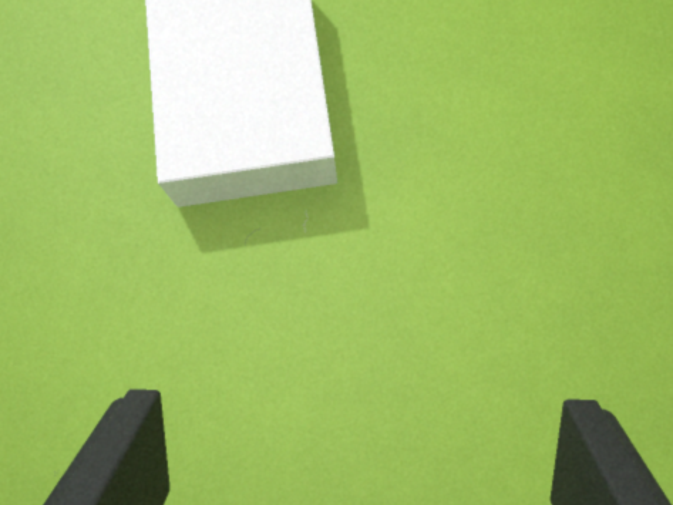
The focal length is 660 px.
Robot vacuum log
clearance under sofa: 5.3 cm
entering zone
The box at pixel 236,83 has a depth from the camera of 26.7 cm.
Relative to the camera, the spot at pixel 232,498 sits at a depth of 24.8 cm.
